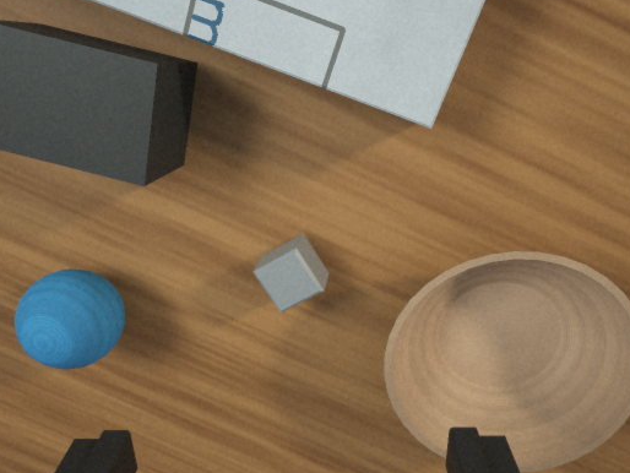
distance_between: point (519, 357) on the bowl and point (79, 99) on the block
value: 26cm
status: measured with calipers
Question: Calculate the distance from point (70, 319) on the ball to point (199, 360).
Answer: 9cm

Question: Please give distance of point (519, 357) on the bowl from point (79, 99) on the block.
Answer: 26cm

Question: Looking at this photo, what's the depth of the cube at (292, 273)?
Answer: 27cm

